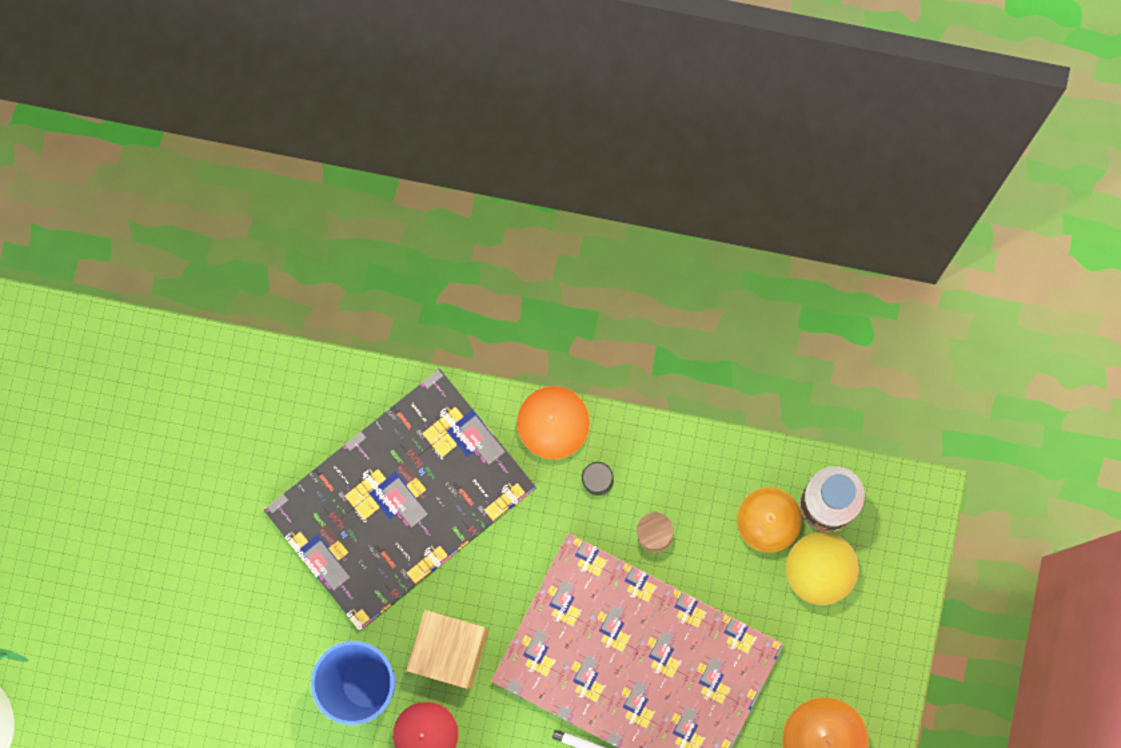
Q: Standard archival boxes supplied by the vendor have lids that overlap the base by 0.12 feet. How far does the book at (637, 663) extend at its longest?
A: about 0.7 feet
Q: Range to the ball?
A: about 7.1 feet
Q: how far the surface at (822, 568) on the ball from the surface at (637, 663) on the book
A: about 0.6 feet
